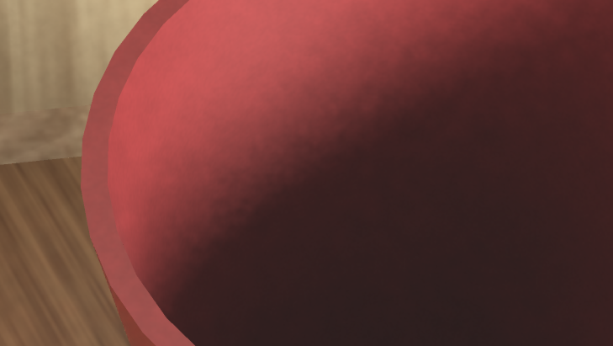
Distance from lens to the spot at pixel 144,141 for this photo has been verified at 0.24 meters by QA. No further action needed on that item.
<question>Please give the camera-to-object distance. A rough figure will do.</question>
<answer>0.24 meters</answer>
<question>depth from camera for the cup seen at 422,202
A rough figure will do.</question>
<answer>Around 0.3 meters</answer>
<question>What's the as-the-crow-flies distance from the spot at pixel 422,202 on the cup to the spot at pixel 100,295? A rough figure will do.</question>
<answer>Around 0.09 meters</answer>
